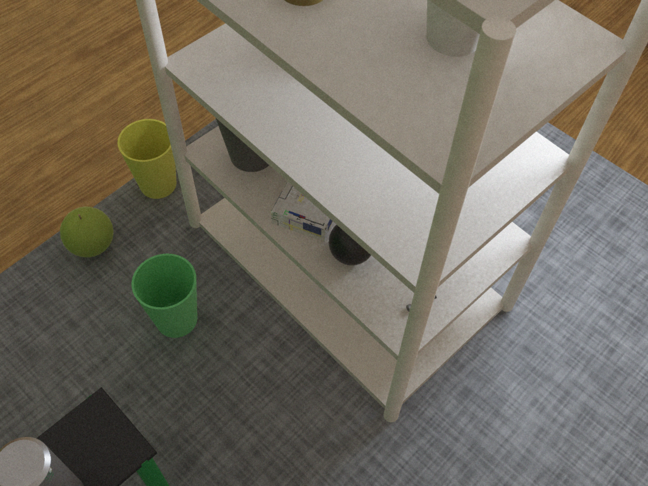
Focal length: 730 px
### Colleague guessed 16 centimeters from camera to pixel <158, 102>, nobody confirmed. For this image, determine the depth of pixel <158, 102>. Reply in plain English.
The camera is separated from pixel <158, 102> by 209.2 centimeters.

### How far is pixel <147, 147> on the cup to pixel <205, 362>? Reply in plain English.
A straight line from pixel <147, 147> on the cup to pixel <205, 362> would be 36.1 centimeters long.

